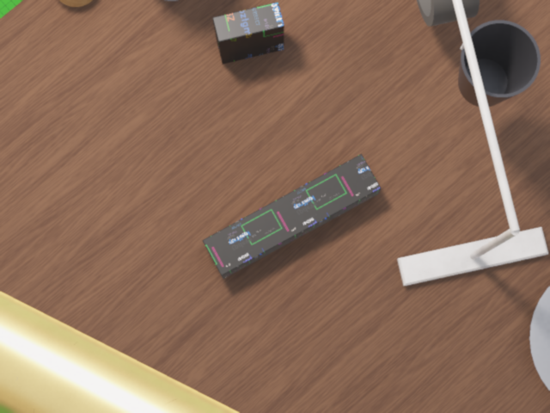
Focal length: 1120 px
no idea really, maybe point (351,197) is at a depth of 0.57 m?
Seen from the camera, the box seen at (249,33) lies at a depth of 1.17 m.
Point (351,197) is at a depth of 1.19 m.
